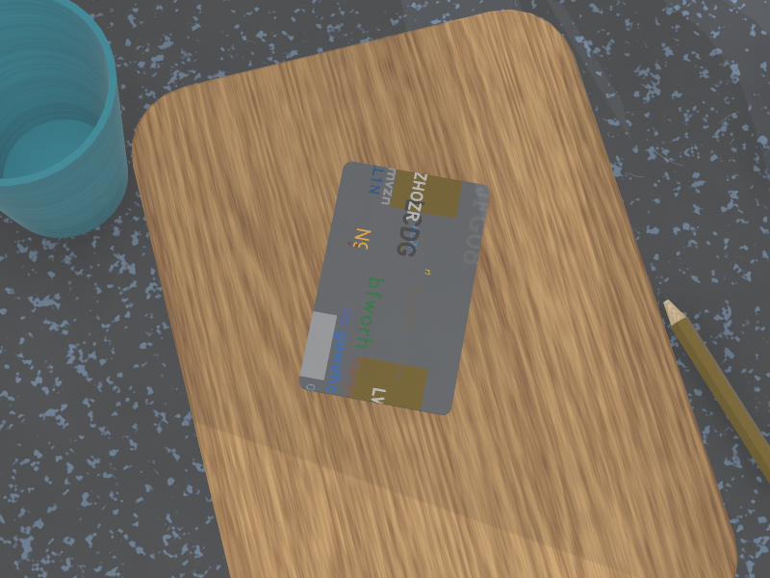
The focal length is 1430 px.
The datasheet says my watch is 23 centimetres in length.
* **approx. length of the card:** 8.6 centimetres.
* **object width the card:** 5.4 centimetres.
